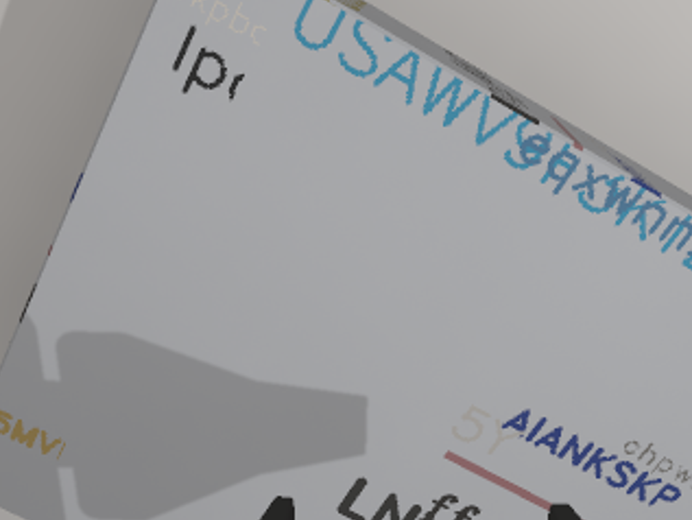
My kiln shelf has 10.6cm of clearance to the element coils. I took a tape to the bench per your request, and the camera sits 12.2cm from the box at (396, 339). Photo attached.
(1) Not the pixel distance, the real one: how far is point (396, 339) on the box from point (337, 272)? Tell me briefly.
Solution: Between point (396, 339) on the box and point (337, 272), the distance is 1.5cm.
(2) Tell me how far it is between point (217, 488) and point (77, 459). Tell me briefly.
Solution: Point (217, 488) and point (77, 459) are 2.6cm apart.
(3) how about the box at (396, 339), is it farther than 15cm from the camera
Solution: no
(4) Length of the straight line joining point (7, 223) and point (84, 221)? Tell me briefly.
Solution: Measured point to point, point (7, 223) and point (84, 221) are 4.7cm apart.
